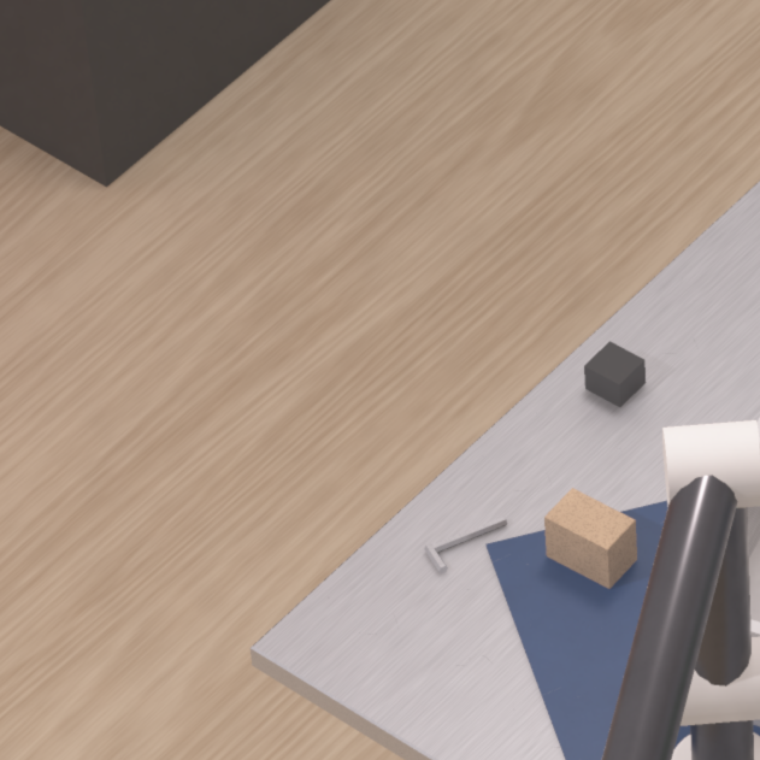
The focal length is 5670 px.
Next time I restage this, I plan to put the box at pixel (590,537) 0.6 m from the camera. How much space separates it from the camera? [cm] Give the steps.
Physical span ≈ 8.5 cm
Edges: (547, 515), (634, 561)
Span in the image = √((634 - 547)² + (561 - 515)²) = 98 px
Depth = focal length · physical span / span in the image = 5670 · 8.5 / 98 = 491.8 cm
